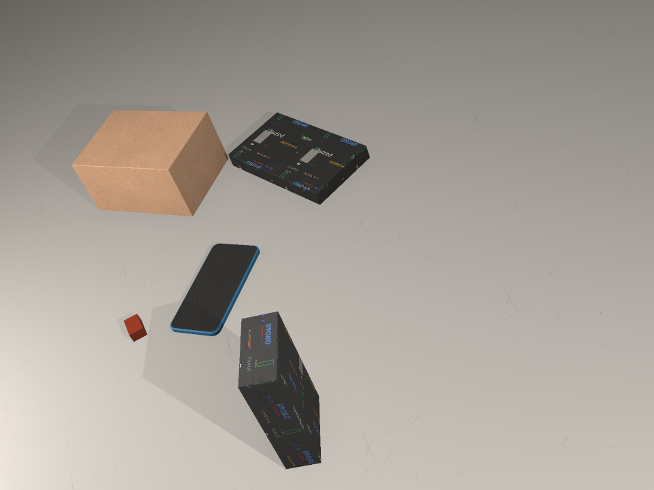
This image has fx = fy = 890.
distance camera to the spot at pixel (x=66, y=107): 65 inches.
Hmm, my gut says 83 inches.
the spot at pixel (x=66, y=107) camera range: 65 inches.
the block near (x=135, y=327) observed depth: 46.1 inches.
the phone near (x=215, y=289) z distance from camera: 46.9 inches.
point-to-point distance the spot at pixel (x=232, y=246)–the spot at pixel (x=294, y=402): 15 inches.
